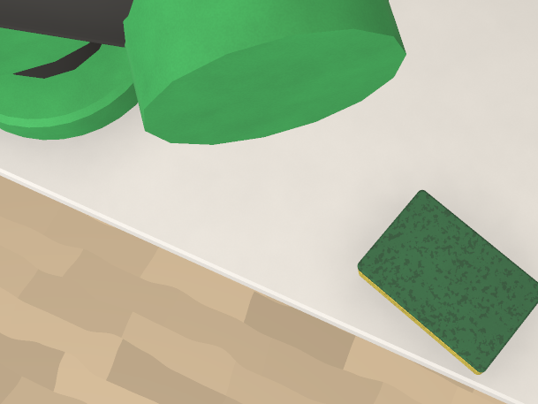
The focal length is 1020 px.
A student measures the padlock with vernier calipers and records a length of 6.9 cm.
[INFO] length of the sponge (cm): 9.2
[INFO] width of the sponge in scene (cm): 6.2
